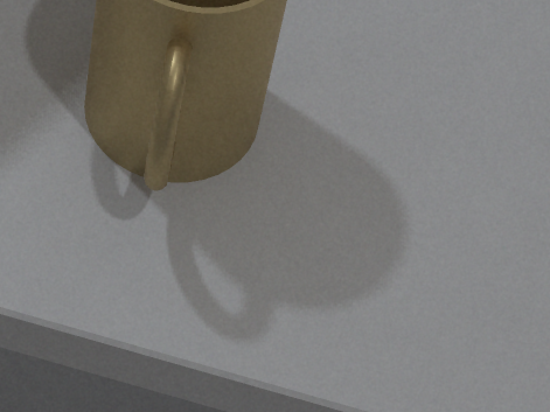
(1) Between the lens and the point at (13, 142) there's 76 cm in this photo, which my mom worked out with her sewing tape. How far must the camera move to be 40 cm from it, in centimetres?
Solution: 36 cm.
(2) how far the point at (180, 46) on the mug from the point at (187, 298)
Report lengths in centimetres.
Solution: 9.8 cm.
